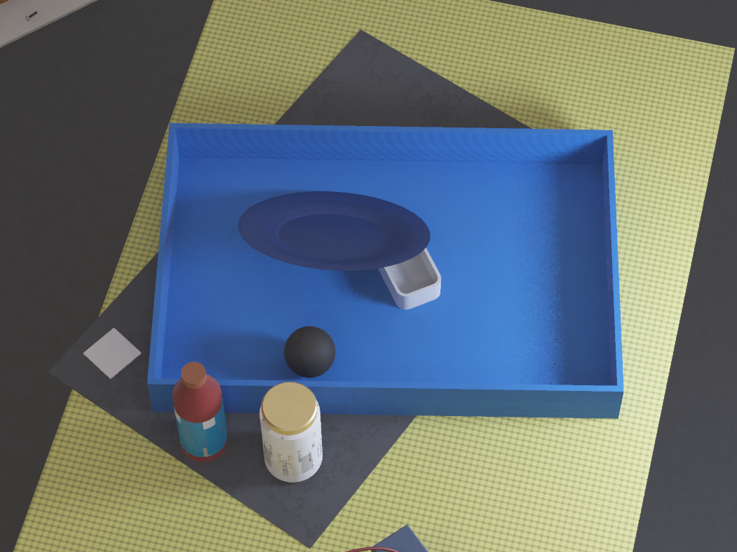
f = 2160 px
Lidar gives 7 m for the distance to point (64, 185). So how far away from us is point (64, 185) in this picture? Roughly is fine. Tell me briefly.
Using the given value, 7 m.

